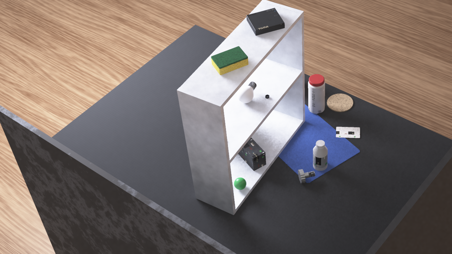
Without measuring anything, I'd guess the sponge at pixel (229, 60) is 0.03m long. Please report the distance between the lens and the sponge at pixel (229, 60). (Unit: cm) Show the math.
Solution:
Actual span ≈ 10.3 cm
Edge pixels: (213, 66), (245, 54)
Apparent span = √((245 − 213)² + (66 − 54)²) = 34 px
Focal length ≈ 740 px
Depth = focal length × actual span ÷ apparent span = 740 × 10.3 ÷ 34 = 224.2 cm
